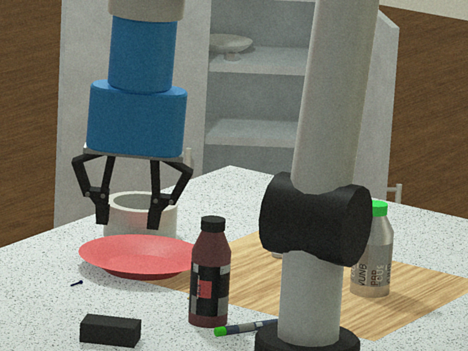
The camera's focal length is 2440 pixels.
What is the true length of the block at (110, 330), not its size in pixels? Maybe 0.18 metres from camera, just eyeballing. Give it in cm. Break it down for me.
Depth ≈ 287.8 cm
Edges: (80, 327), (140, 334)
Apparent span = √((140 - 80)² + (334 - 327)²) = 60 px
Physical span = depth × apparent span / focal length = 287.8 × 60 / 2440 = 7.1 cm
